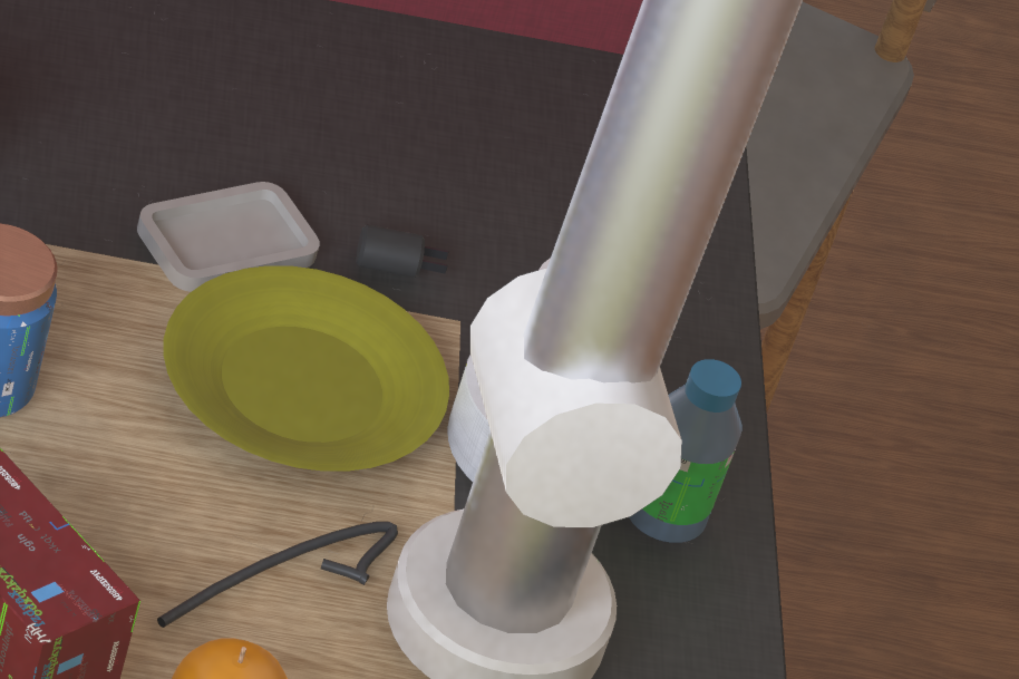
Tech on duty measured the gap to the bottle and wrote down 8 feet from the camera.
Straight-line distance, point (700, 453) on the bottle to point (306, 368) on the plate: 0.8 feet.
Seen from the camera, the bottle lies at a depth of 8 feet.
